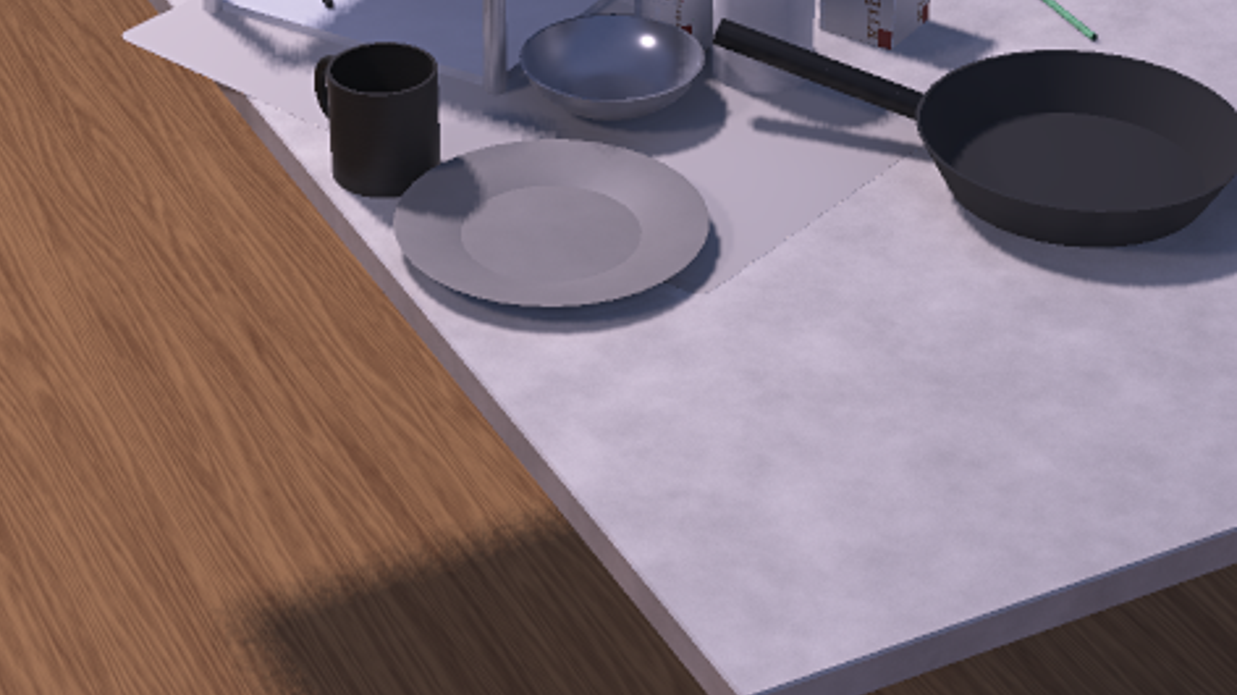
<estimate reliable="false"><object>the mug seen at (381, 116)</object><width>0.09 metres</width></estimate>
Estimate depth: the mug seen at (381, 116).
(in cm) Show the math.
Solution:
True size ≈ 8.0 cm
Opposite edges: (330, 123), (437, 117)
Size in the image = √((437 − 330)² + (123 − 117)²) = 107 px
Focal length ≈ 2640 px
Depth = focal length × true size ÷ size in the image = 2640 × 8.0 ÷ 107 = 197.4 cm
